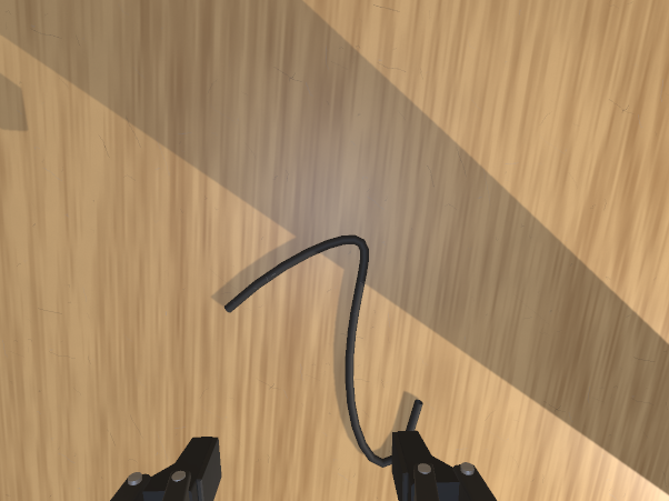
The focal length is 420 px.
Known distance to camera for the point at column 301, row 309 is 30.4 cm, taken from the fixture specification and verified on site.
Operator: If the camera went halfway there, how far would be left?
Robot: 15.2 cm.
